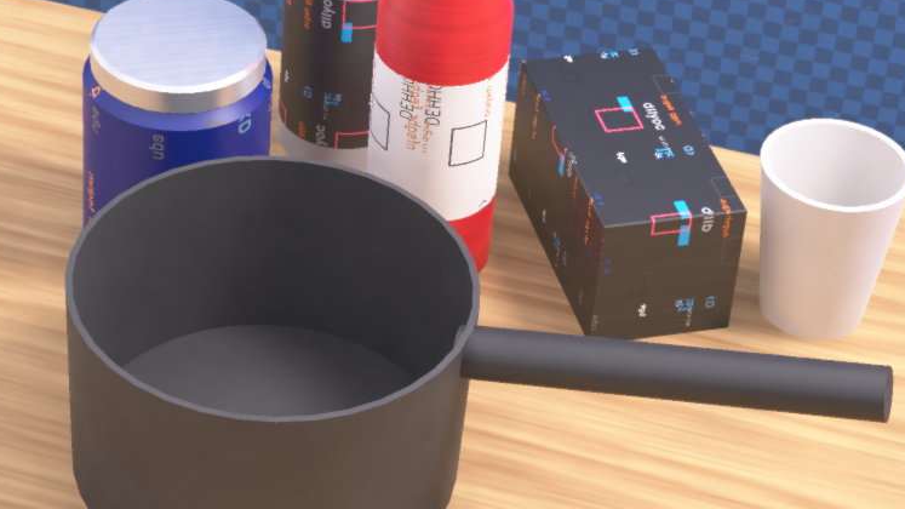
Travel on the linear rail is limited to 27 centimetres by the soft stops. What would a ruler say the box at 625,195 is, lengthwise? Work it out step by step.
Depth ≈ 131.6 cm
Edges: (563, 57), (693, 331)
Apparent size = √((693 - 563)² + (331 - 57)²) = 303 px
Focal length ≈ 2840 px
Physical size = depth · apparent size / focal length = 131.6 · 303 / 2840 = 14.0 cm
